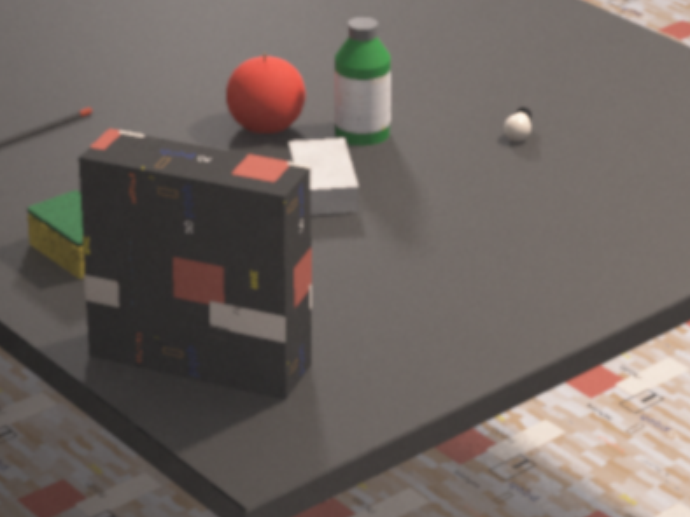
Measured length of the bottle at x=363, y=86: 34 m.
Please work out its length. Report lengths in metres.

I think there's been a mix-up: it looks like 0.13 m, not 34 m.

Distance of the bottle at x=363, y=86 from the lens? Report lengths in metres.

Depth: 2.29 m.

